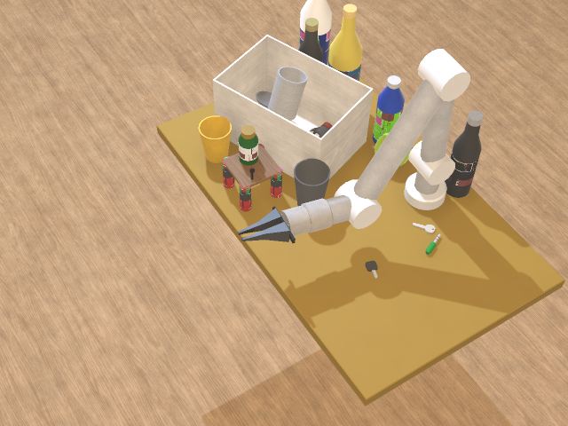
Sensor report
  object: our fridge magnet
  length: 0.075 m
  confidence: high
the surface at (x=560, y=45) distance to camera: 3.6 m
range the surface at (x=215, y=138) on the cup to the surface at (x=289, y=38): 1.6 m
